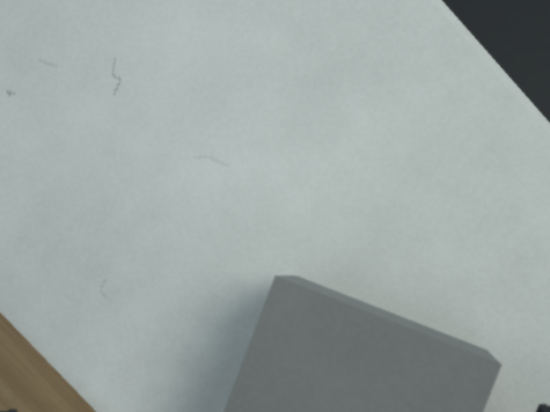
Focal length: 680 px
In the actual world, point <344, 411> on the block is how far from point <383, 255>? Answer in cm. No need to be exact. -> 4 centimeters.
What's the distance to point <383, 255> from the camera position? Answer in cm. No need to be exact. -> 14 centimeters.
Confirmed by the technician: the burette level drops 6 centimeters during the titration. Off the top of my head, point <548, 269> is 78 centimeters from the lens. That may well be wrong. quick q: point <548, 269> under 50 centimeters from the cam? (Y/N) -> Y.
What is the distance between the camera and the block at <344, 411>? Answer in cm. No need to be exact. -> 11 centimeters.
